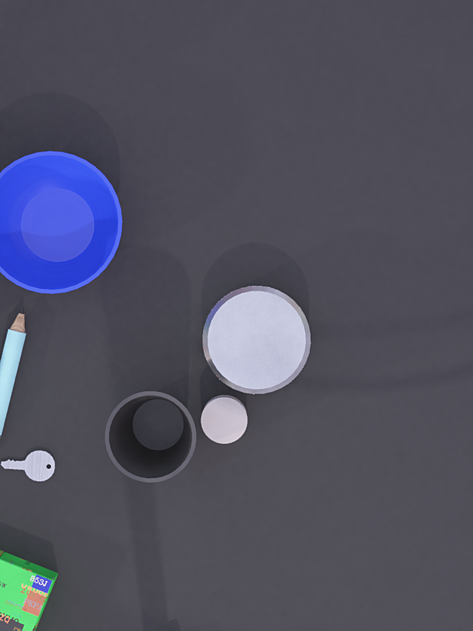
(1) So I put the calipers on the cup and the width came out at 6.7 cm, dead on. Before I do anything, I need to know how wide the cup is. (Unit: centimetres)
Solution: 6.7 cm
